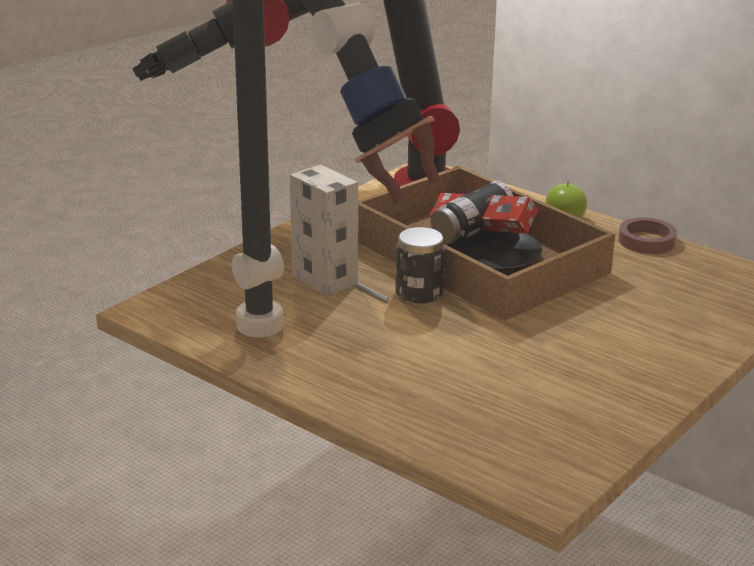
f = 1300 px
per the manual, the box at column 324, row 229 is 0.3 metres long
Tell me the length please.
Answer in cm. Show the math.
True size = 30.0 cm (as stated)
No estimate is needed, so the answer is 30.0 cm.
